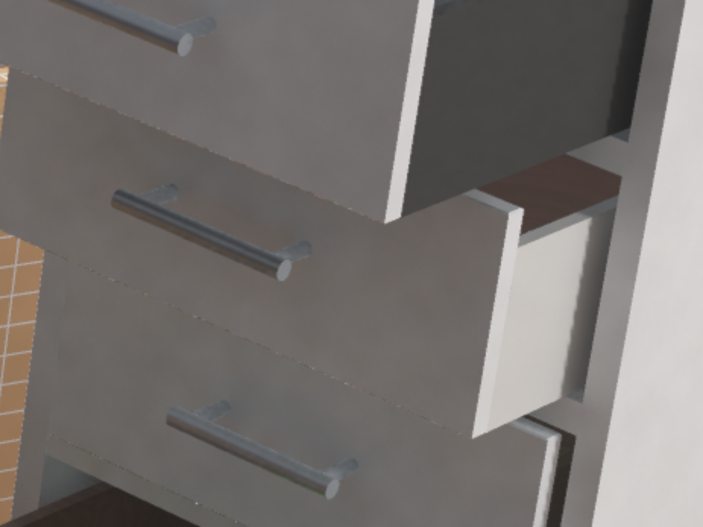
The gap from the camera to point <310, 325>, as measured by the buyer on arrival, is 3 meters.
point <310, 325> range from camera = 3 meters.
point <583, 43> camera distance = 2.89 meters.
